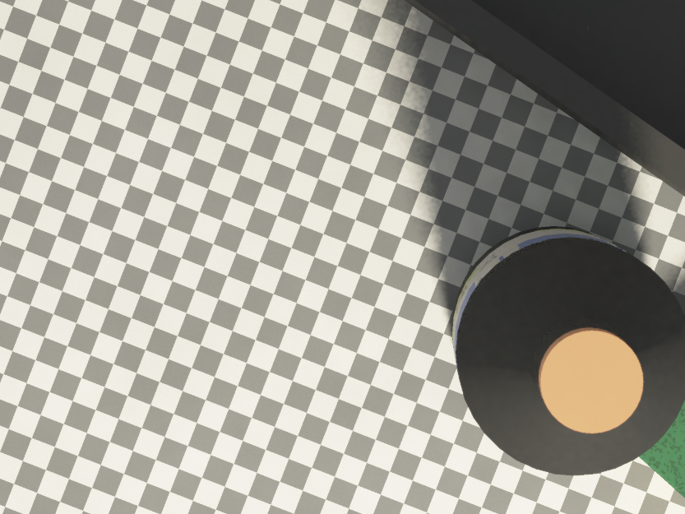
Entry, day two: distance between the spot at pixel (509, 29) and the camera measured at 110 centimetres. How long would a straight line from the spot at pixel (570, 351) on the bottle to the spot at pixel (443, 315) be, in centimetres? 25.3
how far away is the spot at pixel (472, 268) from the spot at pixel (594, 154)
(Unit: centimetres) 5.2
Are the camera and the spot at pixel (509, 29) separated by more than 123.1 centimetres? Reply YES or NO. NO
